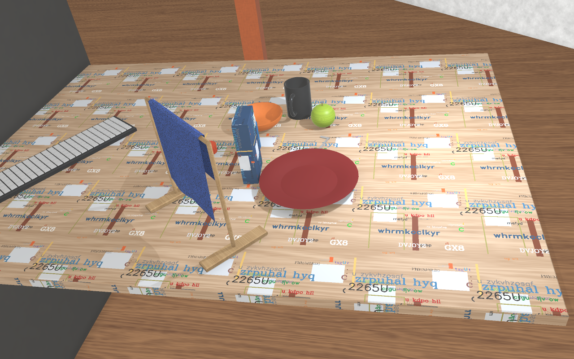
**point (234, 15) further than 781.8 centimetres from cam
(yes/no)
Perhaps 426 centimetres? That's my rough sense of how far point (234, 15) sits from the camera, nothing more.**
No

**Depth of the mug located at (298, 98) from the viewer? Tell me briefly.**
Around 145.5 centimetres.

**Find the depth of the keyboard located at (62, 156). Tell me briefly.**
It's 145.3 centimetres away.

